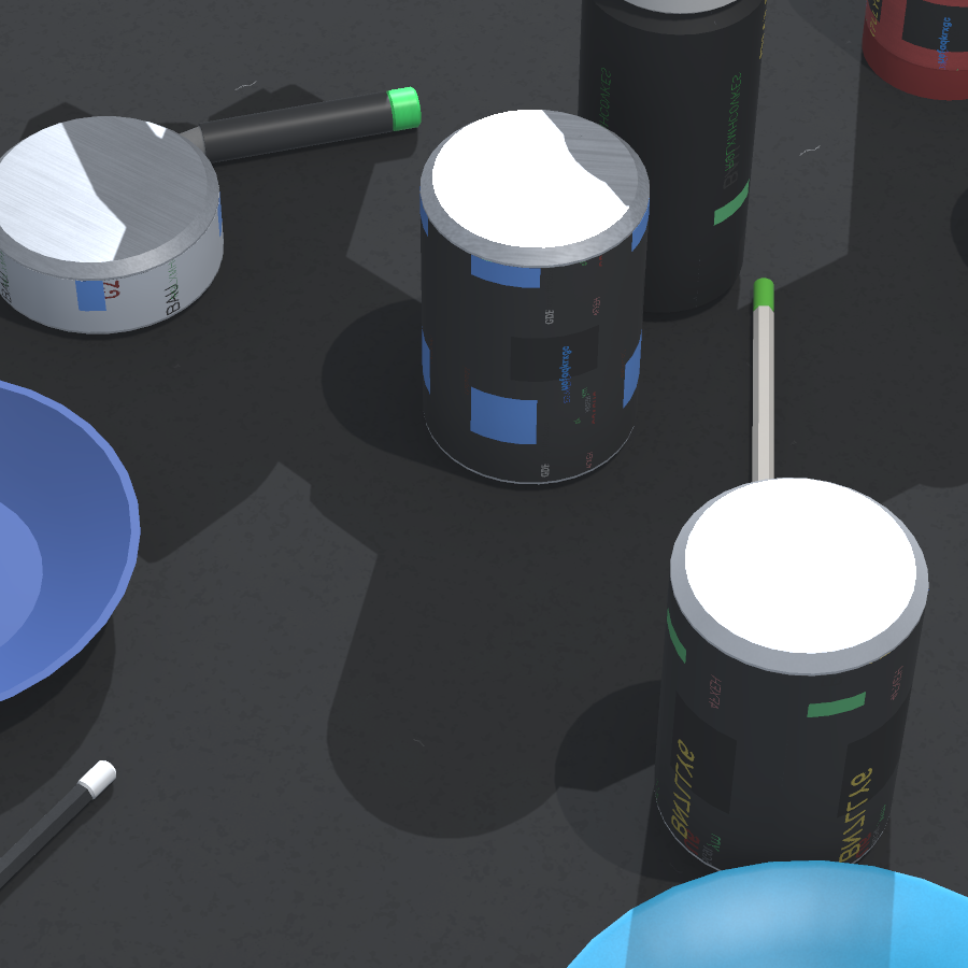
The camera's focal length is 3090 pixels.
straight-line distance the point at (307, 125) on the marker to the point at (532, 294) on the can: 8 in
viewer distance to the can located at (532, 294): 39 in
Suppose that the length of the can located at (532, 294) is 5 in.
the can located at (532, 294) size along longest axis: 5 in
